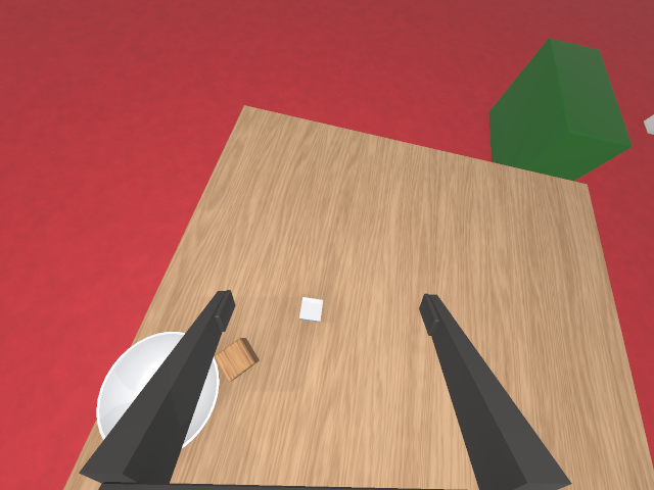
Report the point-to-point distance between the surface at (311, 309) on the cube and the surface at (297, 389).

114 mm

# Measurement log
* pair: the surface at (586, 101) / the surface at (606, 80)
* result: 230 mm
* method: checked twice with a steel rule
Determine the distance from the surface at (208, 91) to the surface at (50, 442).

1727 mm

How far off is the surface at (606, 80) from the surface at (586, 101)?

230 mm

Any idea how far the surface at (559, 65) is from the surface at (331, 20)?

1507 mm

